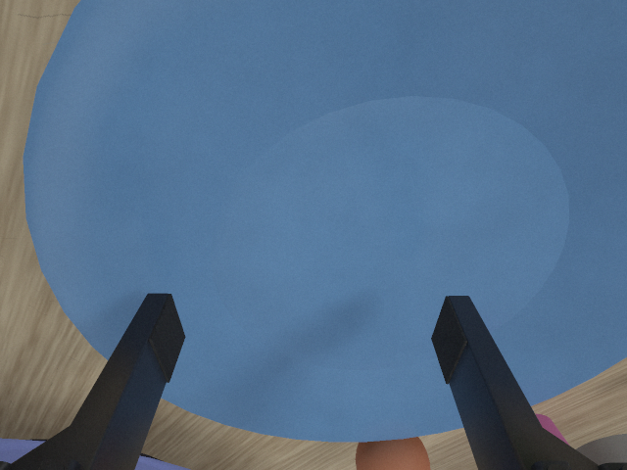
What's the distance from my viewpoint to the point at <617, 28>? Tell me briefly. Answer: Roughly 7.9 centimetres.
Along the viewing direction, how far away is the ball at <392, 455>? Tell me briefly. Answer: Roughly 18.8 centimetres from the viewpoint.
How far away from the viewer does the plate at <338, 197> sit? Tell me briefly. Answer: Estimated at 11.3 centimetres.
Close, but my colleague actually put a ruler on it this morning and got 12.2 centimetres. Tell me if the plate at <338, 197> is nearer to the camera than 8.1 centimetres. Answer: no
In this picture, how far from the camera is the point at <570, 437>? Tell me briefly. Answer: 26.1 centimetres from the camera.
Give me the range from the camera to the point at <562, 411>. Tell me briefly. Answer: 23.6 centimetres from the camera.
